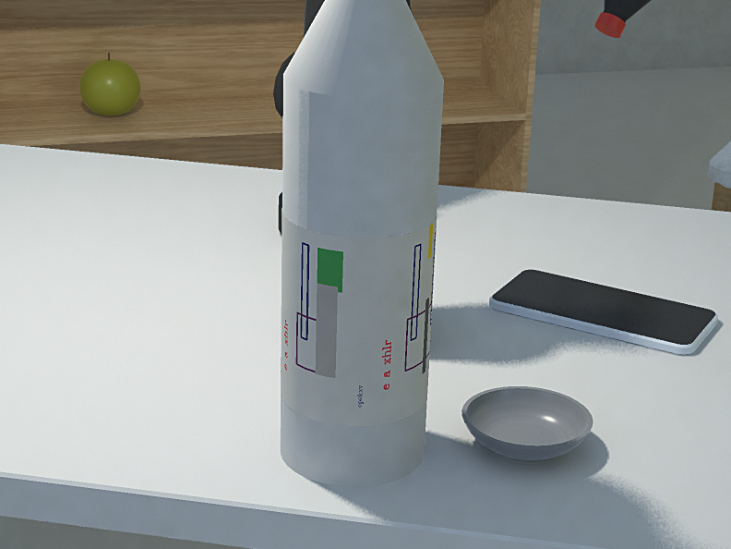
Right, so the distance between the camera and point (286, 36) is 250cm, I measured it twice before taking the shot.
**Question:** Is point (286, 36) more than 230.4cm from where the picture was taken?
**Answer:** Yes

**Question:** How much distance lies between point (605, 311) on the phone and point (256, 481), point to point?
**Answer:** Straight line: 39.8cm.

